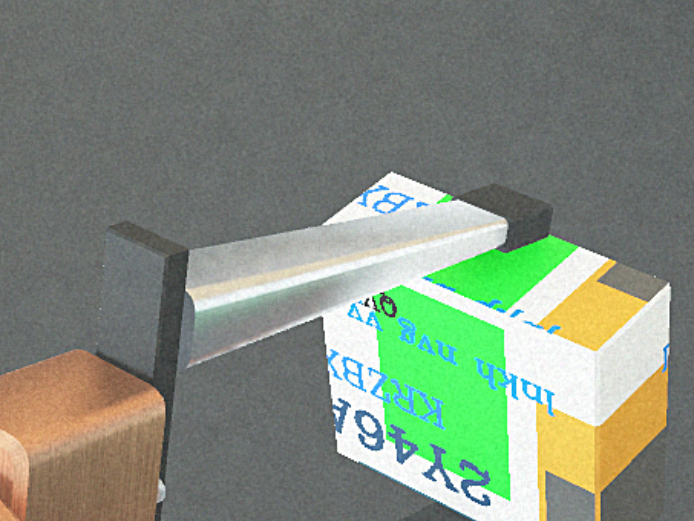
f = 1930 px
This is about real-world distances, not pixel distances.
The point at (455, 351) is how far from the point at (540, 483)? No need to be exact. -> I'd say 4 cm.
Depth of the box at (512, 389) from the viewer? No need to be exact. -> I'd say 43 cm.
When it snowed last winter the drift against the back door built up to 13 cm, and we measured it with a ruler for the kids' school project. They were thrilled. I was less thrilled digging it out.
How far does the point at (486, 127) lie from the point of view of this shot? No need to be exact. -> Estimated at 164 cm.
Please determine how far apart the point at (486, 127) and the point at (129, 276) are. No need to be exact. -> It comes to 132 cm.
